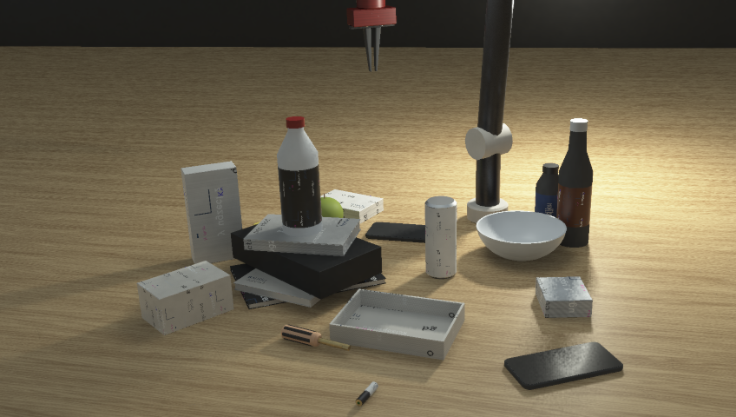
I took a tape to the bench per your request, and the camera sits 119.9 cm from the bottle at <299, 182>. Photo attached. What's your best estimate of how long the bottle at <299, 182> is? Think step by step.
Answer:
Depth ≈ 119.9 cm (your figure)
Endpoints: (295, 116), (302, 236)
Apparent size = √((302 - 295)² + (236 - 116)²) = 120 px
Focal length ≈ 780 px
True size = depth · apparent size / focal length = 119.9 · 120 / 780 = 18.4 cm
